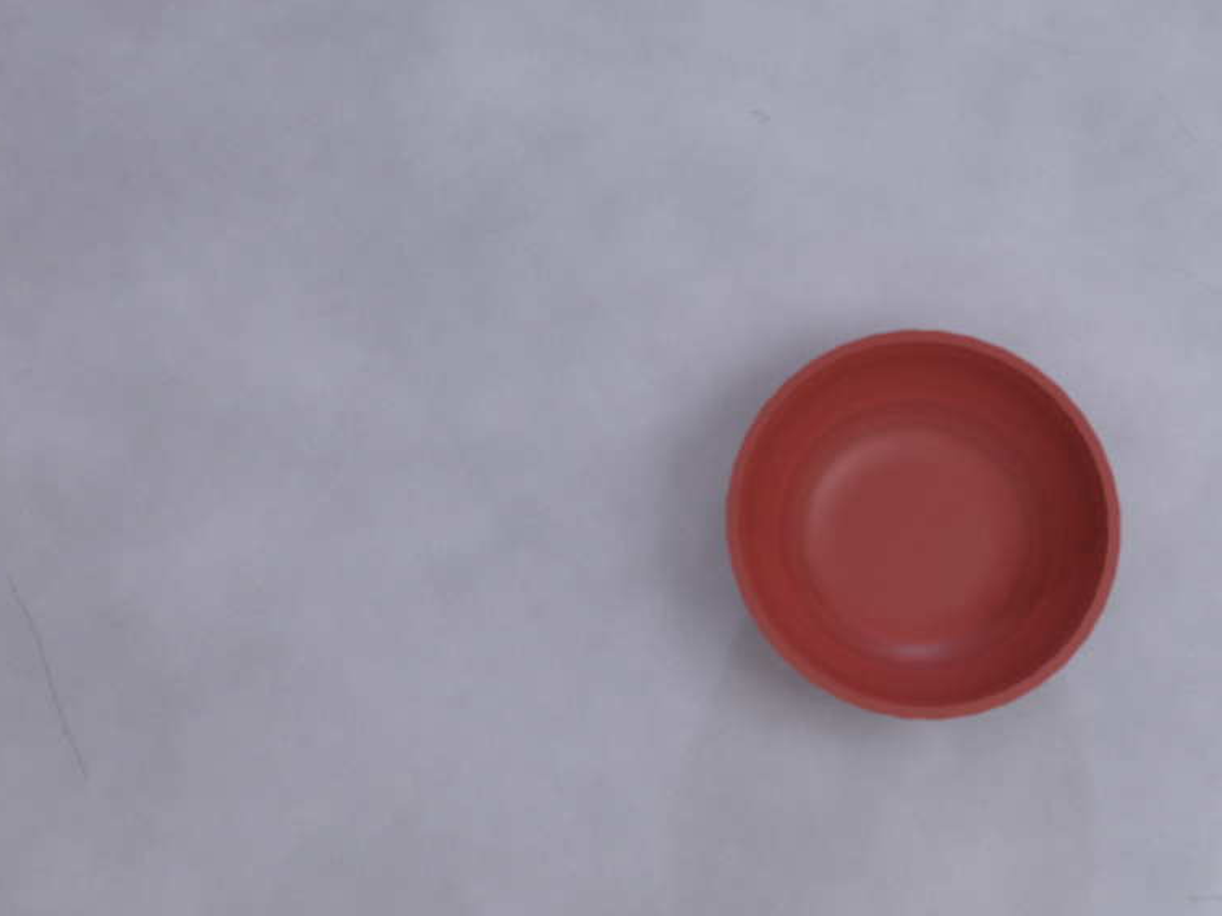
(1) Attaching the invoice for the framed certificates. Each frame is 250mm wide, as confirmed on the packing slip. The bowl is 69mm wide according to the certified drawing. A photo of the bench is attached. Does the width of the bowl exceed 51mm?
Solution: yes
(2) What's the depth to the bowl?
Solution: 445mm
